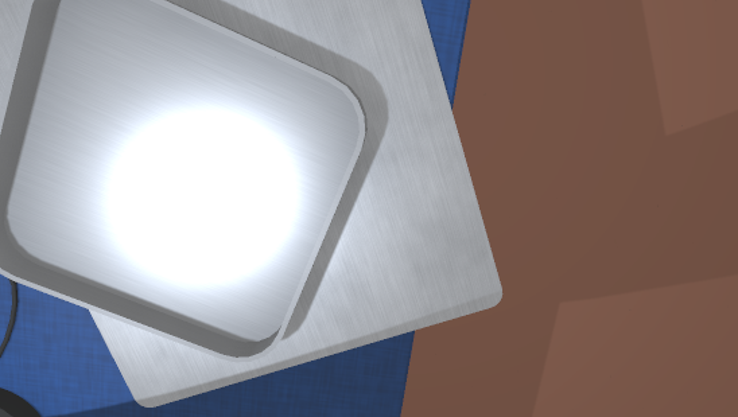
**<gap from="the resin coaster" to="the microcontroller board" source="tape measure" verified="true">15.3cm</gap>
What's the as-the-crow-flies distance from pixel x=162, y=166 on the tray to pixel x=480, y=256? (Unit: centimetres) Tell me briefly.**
Somewhere around 22.6cm.

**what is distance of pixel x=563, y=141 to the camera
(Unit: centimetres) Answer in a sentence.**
It's roughly 99.8cm from the lens.

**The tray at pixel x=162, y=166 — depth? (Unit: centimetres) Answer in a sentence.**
I'd estimate 38.8cm.

